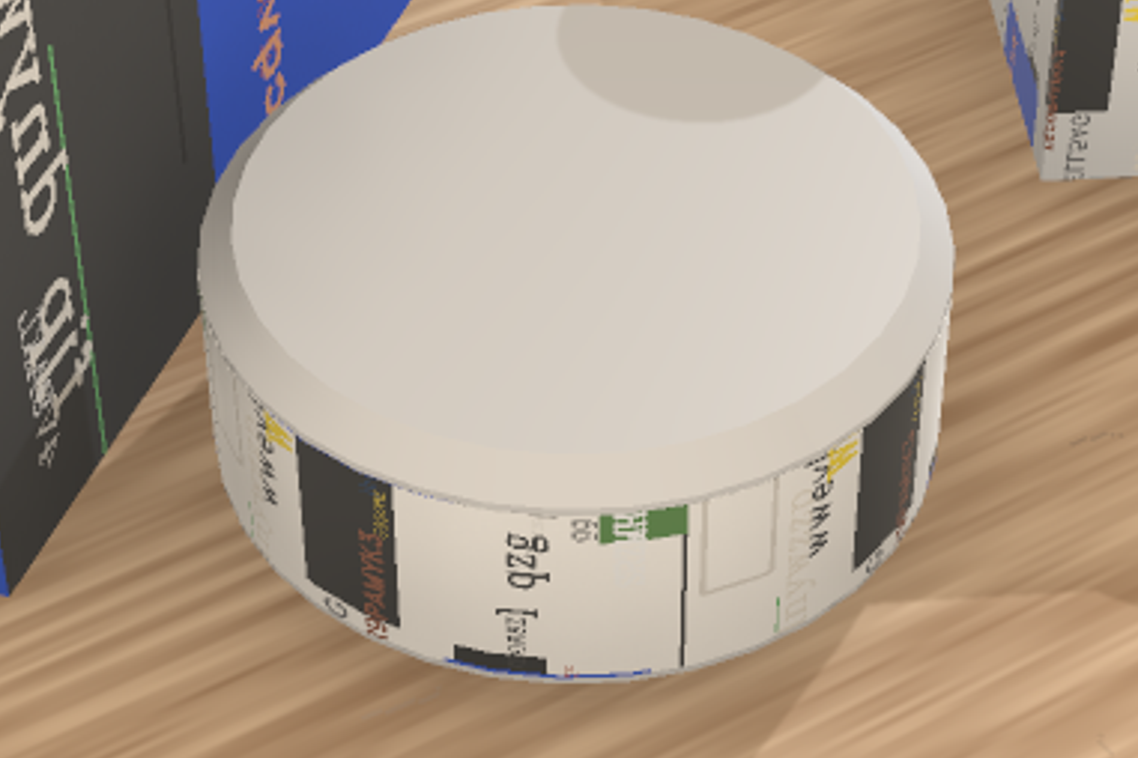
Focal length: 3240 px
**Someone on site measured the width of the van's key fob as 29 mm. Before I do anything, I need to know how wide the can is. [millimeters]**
81 mm.

